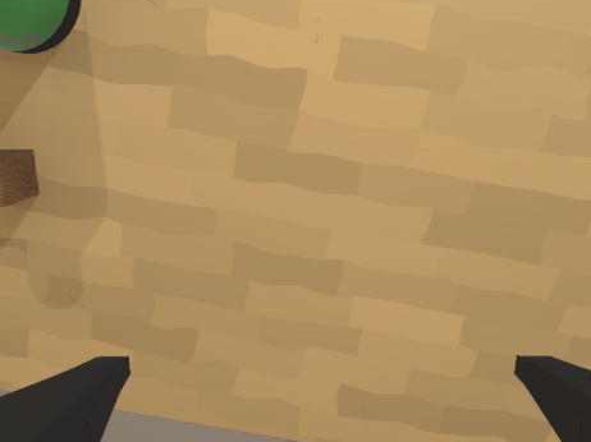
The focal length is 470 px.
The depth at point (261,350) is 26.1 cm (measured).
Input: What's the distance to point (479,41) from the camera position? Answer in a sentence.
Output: The z-distance from the camera to point (479,41) is 22.3 cm.
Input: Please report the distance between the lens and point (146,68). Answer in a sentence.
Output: The scene depth at point (146,68) is 22.4 cm.
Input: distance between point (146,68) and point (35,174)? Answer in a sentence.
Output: The distance from point (146,68) to point (35,174) is 7.9 cm.
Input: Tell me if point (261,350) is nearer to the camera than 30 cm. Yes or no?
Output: yes
